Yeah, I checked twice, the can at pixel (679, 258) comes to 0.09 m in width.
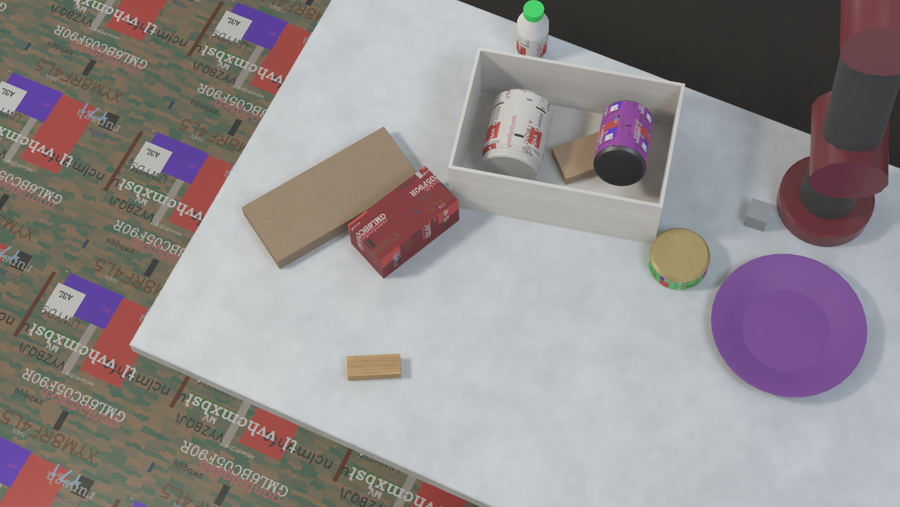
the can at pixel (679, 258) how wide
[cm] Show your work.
Real span = 9.0 cm (given)
So the width is 9.0 cm.
